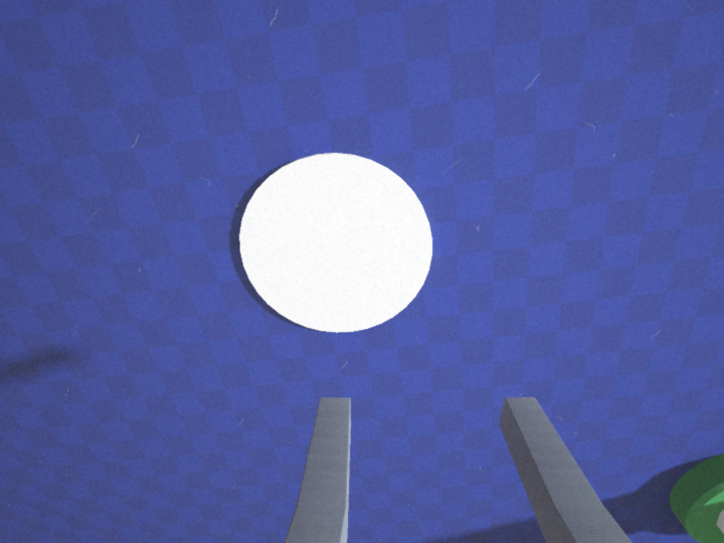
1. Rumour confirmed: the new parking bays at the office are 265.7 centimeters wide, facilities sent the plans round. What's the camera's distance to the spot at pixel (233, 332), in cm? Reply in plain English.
It's about 24.4 centimeters away.
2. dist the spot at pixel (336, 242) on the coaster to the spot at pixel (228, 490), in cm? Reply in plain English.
About 23.1 centimeters, straight-line.
